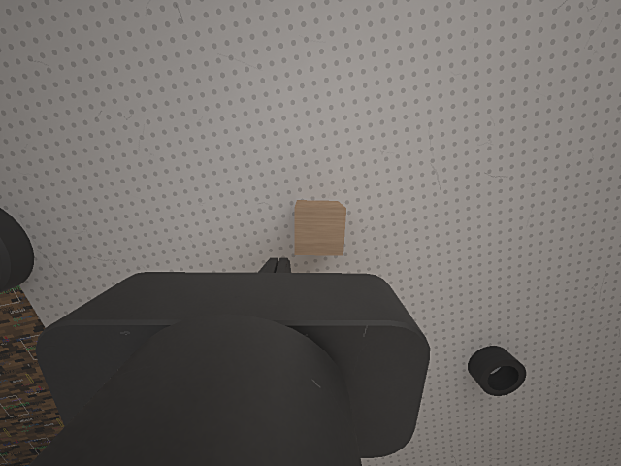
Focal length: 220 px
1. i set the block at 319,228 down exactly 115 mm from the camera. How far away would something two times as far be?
230 mm.
